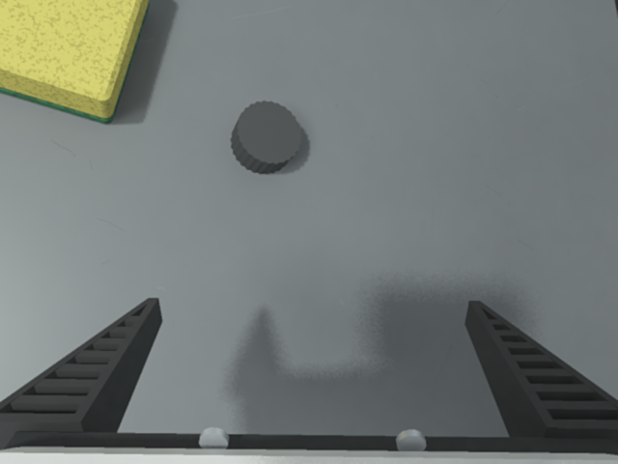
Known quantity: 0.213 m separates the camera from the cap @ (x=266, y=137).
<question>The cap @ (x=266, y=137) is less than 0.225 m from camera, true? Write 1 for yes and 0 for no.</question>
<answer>1</answer>
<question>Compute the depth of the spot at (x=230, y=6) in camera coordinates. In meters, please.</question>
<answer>Roughly 0.239 m.</answer>
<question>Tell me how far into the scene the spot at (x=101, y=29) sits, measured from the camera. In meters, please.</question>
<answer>Roughly 0.186 m.</answer>
